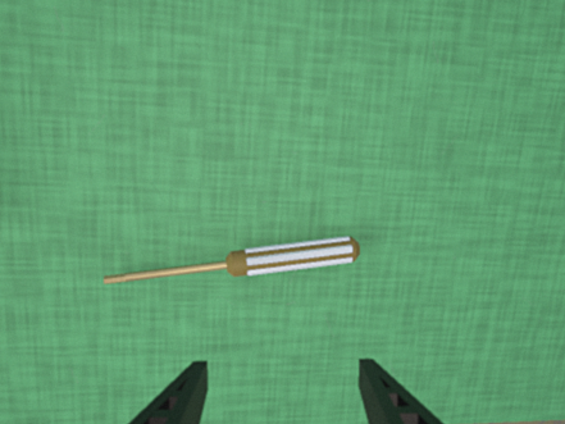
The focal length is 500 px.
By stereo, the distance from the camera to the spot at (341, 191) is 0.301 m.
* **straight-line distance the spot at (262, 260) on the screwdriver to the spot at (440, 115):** 0.136 m
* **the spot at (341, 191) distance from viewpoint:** 0.301 m
